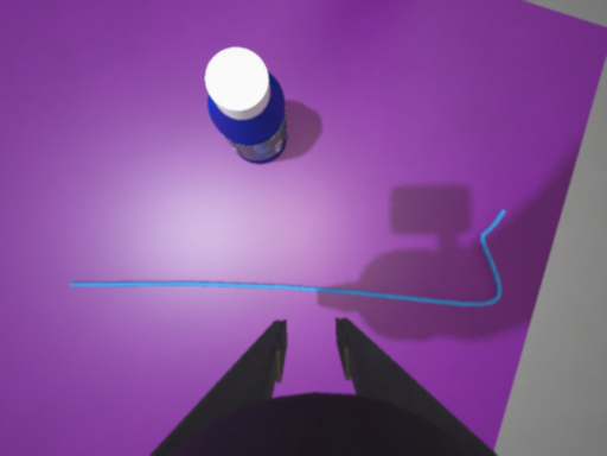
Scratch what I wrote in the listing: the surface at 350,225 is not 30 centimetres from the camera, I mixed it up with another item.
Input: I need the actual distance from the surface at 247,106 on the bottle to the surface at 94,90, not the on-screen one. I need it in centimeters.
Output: about 16.9cm
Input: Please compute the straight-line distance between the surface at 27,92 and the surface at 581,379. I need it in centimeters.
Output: about 155.1cm
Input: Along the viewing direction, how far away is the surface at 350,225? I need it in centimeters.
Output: about 23.6cm
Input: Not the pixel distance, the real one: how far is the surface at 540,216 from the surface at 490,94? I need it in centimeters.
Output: about 11cm
